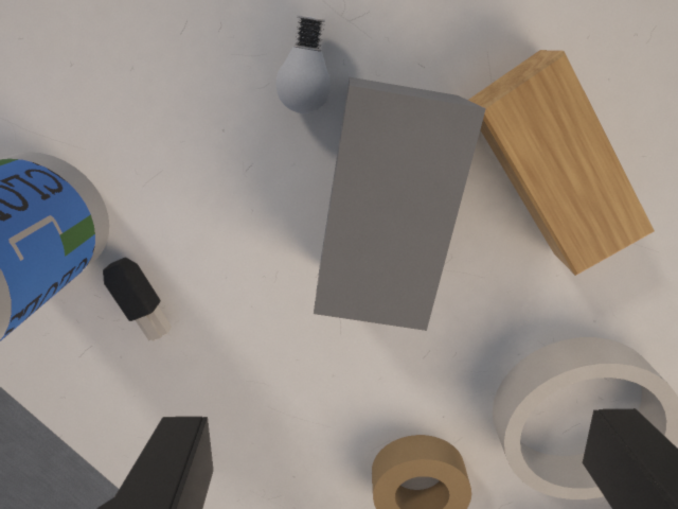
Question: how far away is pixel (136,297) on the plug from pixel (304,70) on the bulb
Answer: Somewhere around 0.138 m.

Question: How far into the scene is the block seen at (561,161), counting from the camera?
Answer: Roughly 0.203 m from the viewpoint.

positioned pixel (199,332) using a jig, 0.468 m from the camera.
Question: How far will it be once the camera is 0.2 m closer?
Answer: Going by the figure you gave, it's 0.268 m.

